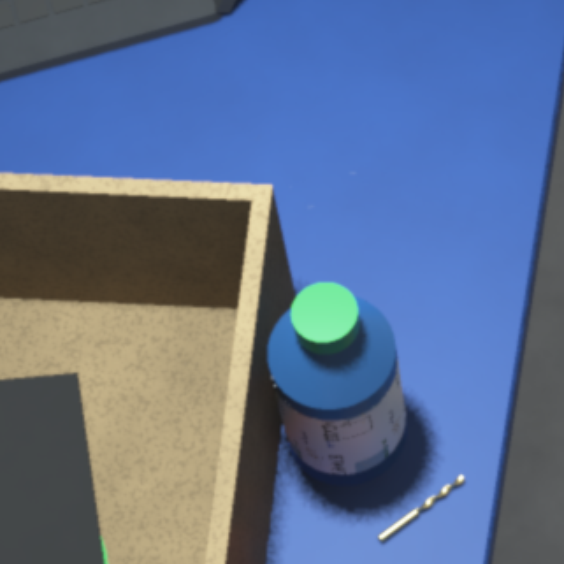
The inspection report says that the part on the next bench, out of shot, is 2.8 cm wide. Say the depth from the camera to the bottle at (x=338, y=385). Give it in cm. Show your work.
Physical size ≈ 5.8 cm
Opposite edges: (277, 396), (399, 371)
Size in the image = √((399 − 277)² + (396 − 371)²) = 125 px
Focal length ≈ 2490 px
Distance from the camera = focal length × physical size ÷ size in the image = 2490 × 5.8 ÷ 125 = 115.5 cm
